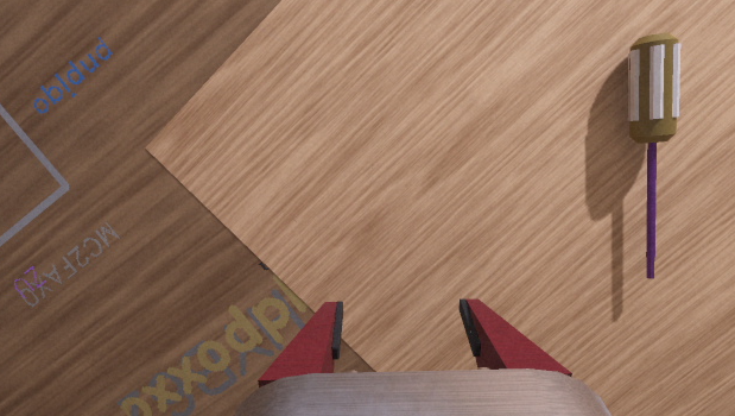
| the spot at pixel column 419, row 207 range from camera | 20.7 cm. |
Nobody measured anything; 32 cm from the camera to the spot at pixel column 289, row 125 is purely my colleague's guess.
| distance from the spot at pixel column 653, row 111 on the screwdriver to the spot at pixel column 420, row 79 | 9.8 cm. |
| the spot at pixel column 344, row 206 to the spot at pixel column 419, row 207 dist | 3.6 cm. |
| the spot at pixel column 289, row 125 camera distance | 20.3 cm. |
